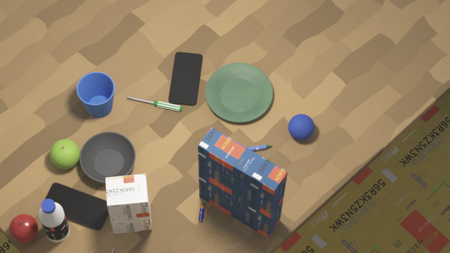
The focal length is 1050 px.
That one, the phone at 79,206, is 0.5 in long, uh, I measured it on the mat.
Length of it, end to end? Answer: Roughly 0.5 ft. The 0.5 in figure must have the wrong number or unit.
